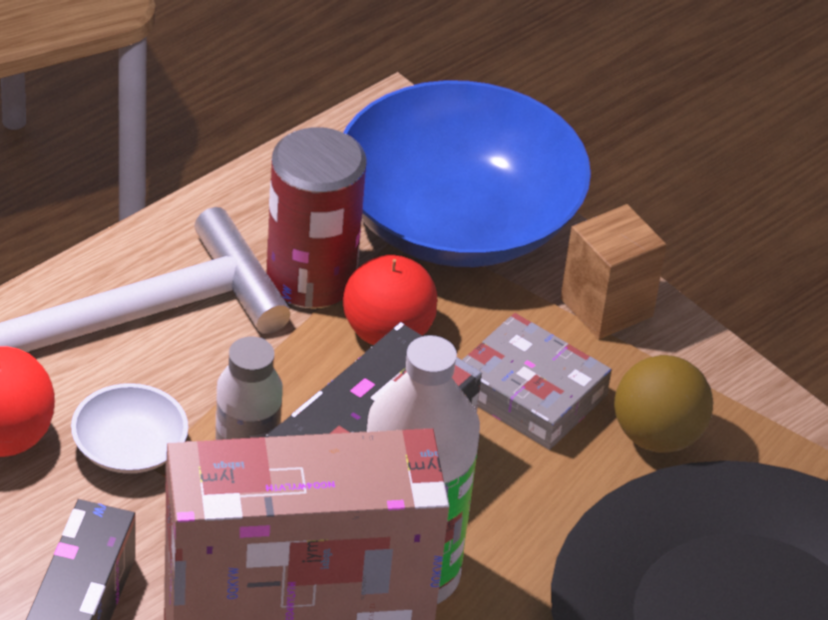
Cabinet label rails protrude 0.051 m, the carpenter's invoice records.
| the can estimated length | 0.13 m |
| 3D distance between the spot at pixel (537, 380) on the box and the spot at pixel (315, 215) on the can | 0.19 m |
